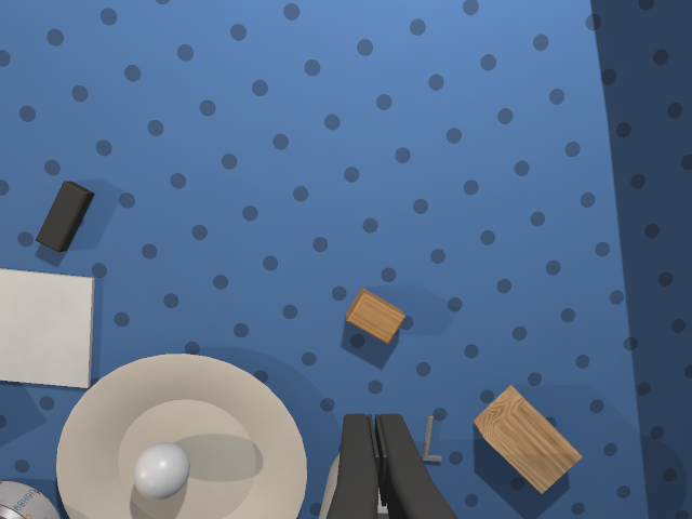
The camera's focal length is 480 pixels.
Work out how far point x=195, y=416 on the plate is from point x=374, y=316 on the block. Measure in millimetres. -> 164 mm
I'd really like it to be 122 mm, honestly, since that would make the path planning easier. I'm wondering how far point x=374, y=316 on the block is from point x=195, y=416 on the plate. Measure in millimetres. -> 164 mm
